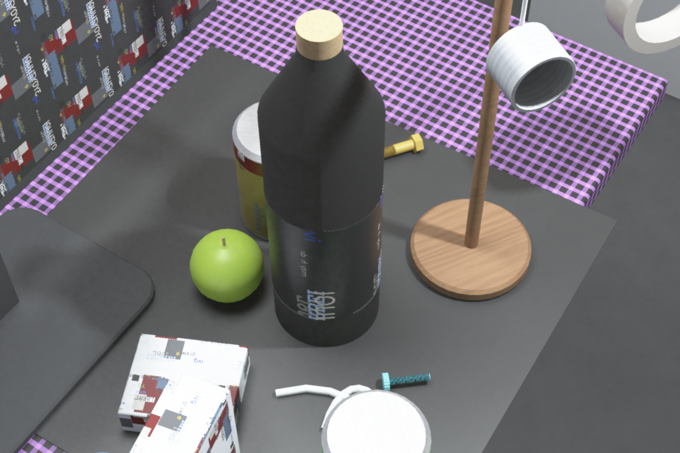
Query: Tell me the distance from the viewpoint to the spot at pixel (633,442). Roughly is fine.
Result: Roughly 188 centimetres.
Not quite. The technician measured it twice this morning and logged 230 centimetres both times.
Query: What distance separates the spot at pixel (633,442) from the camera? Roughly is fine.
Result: 230 centimetres.
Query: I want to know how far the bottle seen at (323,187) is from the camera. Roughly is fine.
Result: Roughly 97 centimetres.
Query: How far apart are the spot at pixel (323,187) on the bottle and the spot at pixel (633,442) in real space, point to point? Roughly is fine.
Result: Roughly 153 centimetres.
